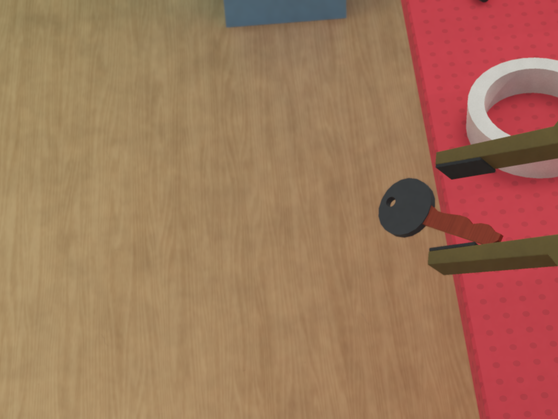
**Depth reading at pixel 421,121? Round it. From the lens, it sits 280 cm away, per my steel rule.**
280 cm.

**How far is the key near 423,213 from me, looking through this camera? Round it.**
64 cm.

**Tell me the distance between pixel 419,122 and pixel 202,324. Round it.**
62 cm.

